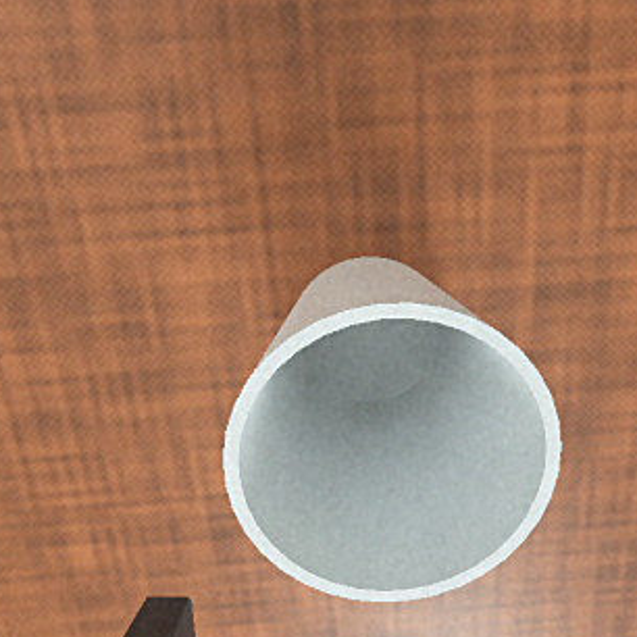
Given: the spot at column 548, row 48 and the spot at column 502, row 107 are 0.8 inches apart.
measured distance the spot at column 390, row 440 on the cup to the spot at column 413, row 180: 3.2 inches
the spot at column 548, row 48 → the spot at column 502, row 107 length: 0.8 inches
